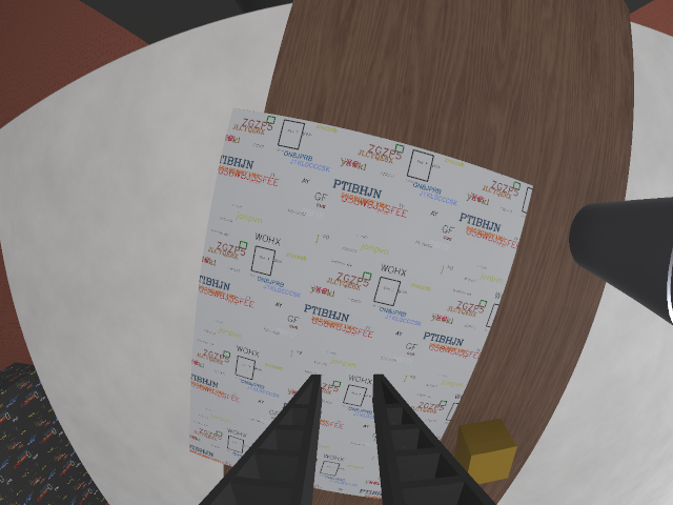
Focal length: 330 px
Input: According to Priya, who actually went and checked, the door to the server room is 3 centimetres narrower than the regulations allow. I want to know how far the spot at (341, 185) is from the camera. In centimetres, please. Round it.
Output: about 21 centimetres
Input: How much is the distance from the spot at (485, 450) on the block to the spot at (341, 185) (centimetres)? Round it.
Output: about 22 centimetres
